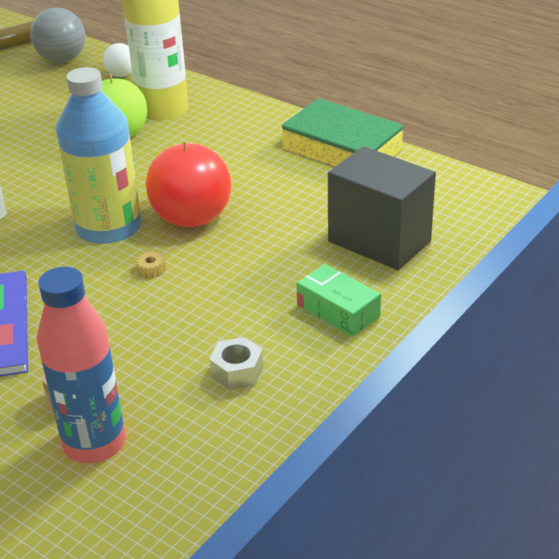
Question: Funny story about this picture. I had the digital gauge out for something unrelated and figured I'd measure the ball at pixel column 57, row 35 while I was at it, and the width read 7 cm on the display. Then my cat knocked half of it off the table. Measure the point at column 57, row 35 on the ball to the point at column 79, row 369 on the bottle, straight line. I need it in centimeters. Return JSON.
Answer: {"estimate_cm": 71.9}

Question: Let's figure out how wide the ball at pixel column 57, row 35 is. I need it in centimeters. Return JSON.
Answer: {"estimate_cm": 7}

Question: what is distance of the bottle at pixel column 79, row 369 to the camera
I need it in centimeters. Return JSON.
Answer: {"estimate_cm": 79.7}

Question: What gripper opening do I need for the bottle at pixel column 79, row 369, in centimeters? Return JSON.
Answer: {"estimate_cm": 5.1}

